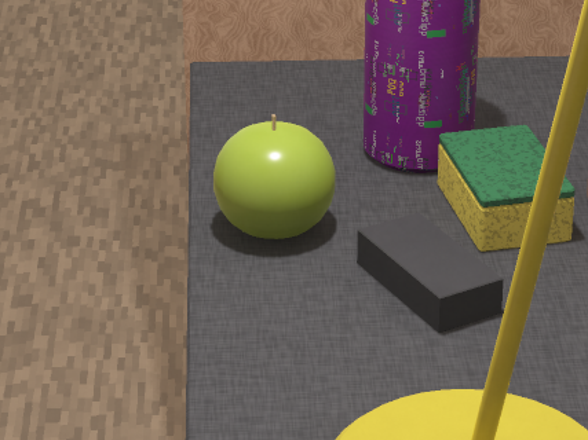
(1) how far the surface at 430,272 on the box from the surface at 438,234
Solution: Somewhere around 0.048 m.
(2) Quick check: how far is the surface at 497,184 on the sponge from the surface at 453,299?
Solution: Somewhere around 0.119 m.
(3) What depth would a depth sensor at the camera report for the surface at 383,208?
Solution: Maybe 1.305 m.
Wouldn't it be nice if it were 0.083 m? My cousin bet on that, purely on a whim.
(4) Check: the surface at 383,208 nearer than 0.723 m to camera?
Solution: Nope
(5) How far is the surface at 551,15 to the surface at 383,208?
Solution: Straight line: 0.531 m.
